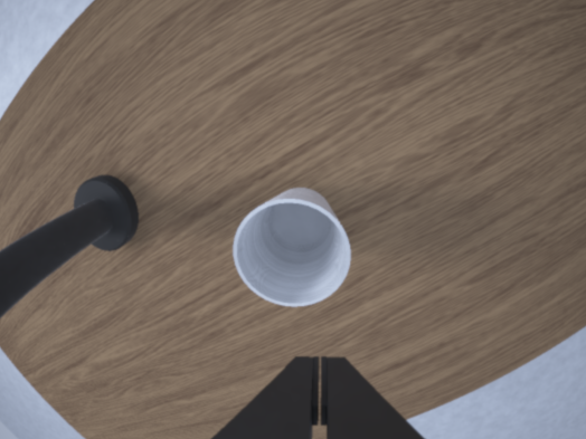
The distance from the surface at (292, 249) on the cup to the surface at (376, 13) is 0.25 m.
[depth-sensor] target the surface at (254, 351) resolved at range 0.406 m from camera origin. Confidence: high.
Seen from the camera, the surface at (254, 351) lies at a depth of 0.406 m.
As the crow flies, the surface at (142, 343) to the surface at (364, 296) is 0.32 m.
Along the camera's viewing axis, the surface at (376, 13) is 0.269 m out.
